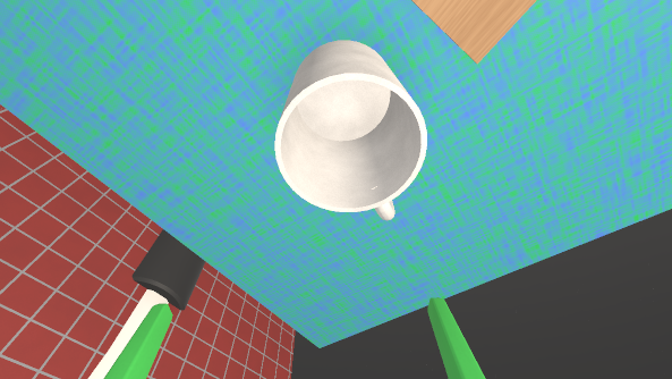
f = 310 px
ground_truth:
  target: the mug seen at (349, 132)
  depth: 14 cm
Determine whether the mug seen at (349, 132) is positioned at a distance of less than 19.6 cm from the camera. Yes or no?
Yes
